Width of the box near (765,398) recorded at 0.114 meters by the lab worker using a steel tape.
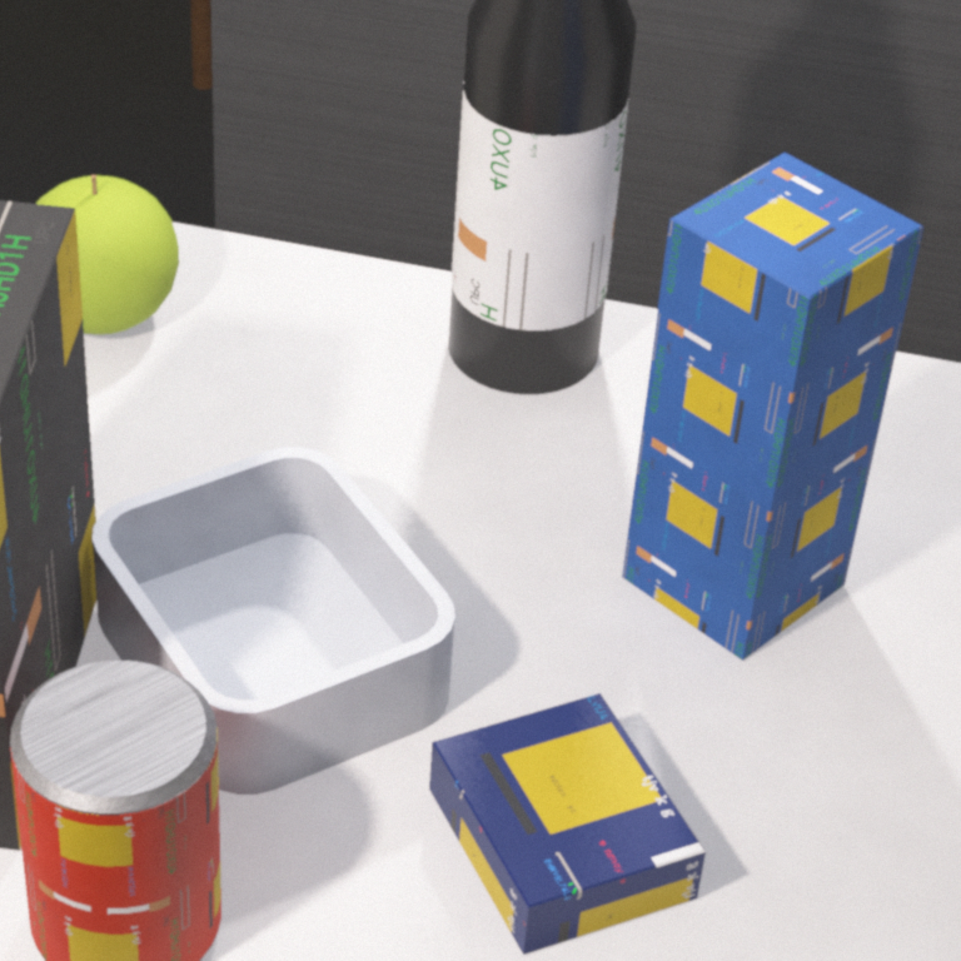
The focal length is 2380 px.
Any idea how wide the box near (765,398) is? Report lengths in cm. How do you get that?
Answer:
Real size ≈ 11.4 cm (your figure)
No estimate is needed, so the answer is 11.4 cm.
